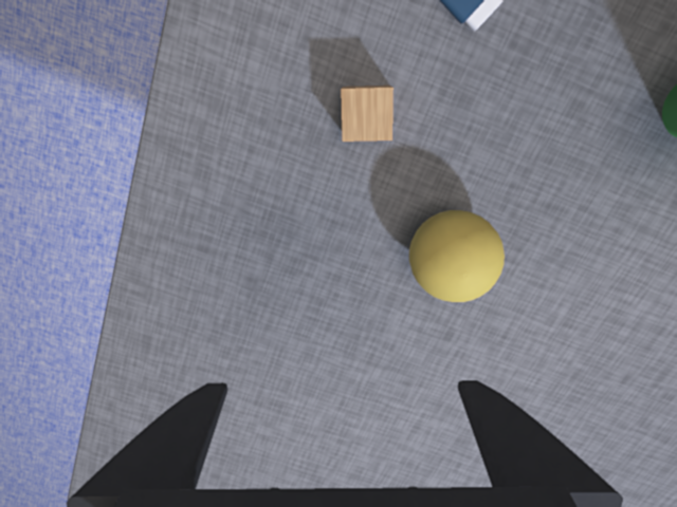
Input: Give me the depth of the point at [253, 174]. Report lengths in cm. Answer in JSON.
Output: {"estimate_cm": 35.2}
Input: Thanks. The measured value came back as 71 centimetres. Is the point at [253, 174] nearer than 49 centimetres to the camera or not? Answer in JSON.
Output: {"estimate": false}
